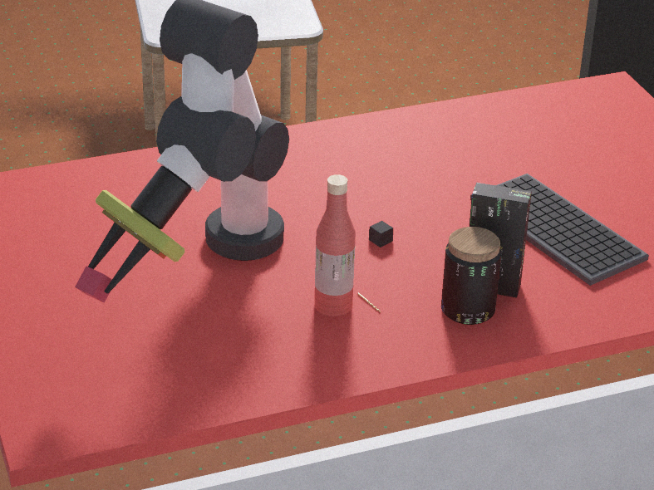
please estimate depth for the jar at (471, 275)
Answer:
Around 7.7 ft.
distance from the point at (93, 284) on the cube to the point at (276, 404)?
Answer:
Around 1 ft.
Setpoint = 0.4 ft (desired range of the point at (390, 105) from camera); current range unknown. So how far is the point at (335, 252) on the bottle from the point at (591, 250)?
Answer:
Around 1.5 ft.
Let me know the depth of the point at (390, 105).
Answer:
Around 14.6 ft.
